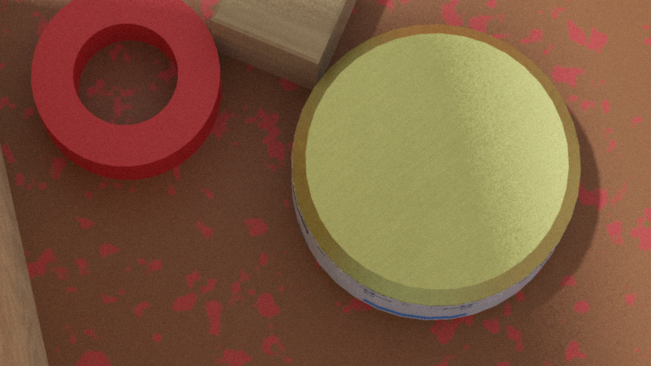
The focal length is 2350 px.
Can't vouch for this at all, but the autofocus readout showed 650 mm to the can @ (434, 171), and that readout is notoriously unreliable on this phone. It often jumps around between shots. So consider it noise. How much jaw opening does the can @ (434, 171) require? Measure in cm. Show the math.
Depth ≈ 68.9 cm
Edge pixels: (305, 105), (560, 238)
Size in the image = √((560 - 305)² + (238 - 105)²) = 288 px
Actual size = depth × size in the image / focal length = 68.9 × 288 / 2350 = 8.4 cm
